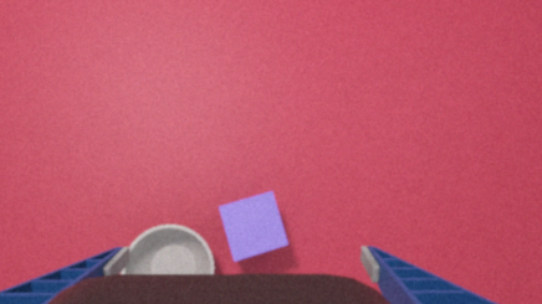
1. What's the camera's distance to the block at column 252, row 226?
Its depth is about 38.5cm.
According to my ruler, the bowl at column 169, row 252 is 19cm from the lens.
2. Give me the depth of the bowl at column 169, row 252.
The depth is 19cm.
